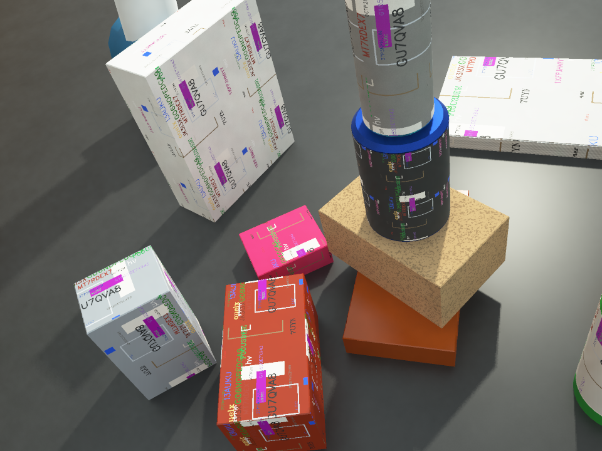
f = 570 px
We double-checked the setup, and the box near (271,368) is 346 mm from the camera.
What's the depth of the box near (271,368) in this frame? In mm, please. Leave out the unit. 346
